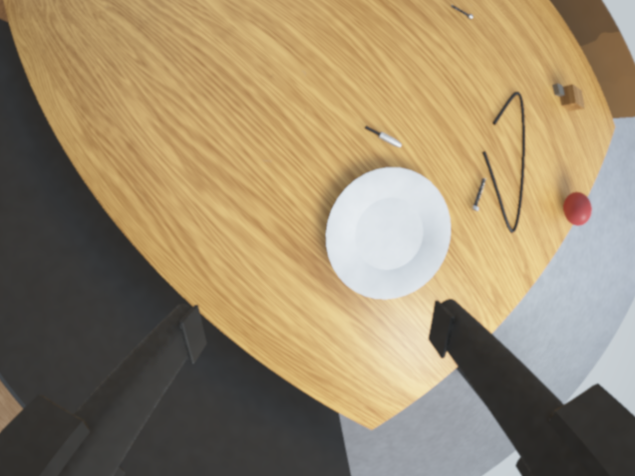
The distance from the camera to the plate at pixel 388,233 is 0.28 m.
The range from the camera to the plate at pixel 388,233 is 0.28 m.
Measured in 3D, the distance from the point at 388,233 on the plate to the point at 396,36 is 0.243 m.
